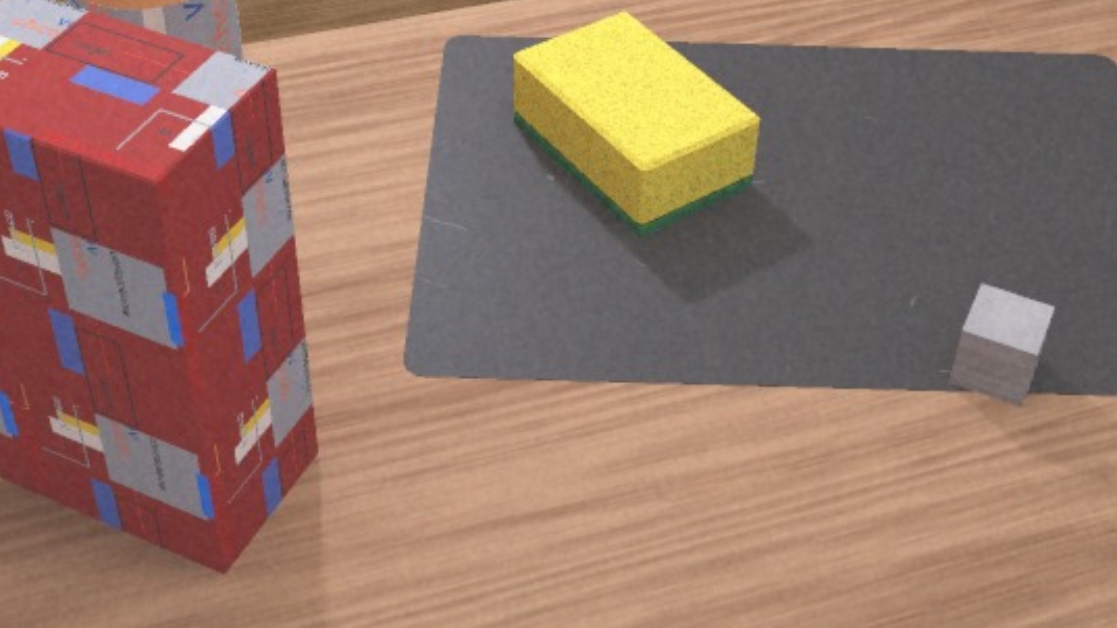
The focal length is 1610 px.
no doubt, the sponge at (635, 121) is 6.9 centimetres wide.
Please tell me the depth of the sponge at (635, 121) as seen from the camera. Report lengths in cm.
65.3

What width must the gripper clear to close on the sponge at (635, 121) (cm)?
6.9

